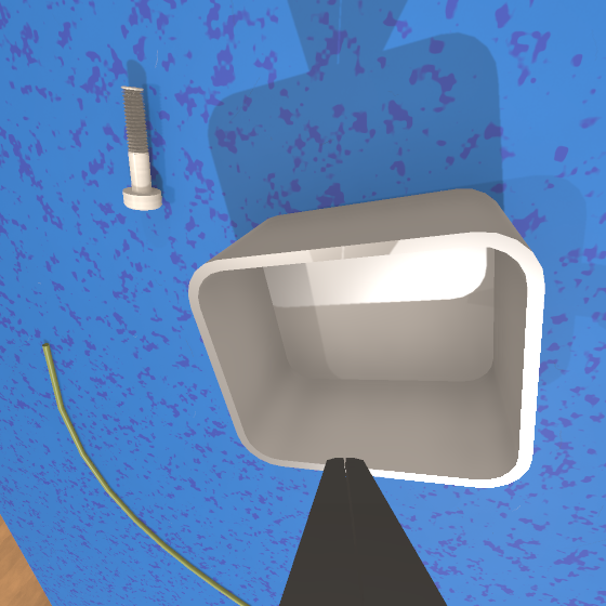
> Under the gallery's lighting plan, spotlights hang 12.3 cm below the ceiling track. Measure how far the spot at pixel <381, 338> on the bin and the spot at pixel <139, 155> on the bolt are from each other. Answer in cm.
Approx. 15.7 cm.
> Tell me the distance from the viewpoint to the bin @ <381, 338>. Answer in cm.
Approx. 20.3 cm.
